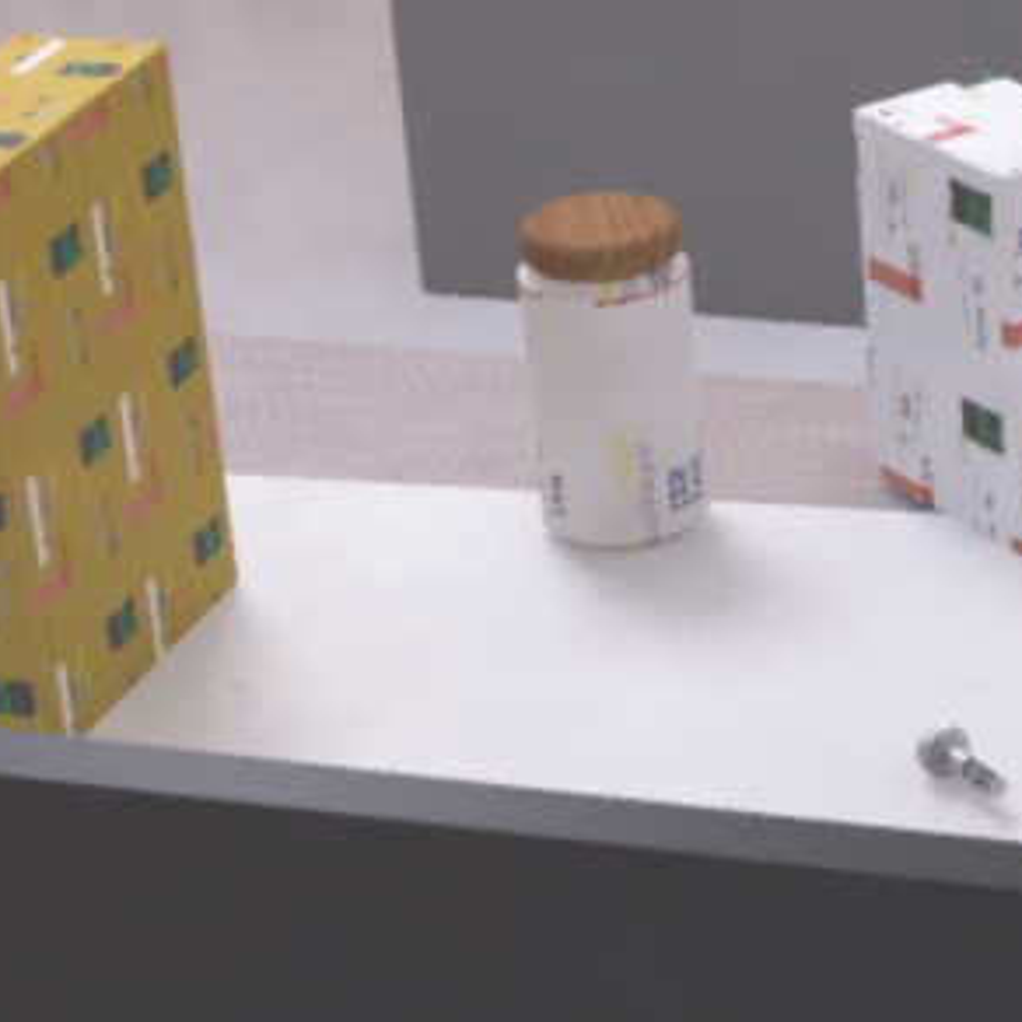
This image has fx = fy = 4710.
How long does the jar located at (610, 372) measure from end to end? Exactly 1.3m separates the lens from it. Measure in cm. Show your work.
Depth ~ 130.0 cm (as stated)
Edges: (596, 193), (628, 552)
Size in the image = sqrt((628 - 596)**2 + (552 - 193)**2) = 360 px
Actual size = depth * size in the image / focal length = 130.0 * 360 / 4710 = 9.9 cm
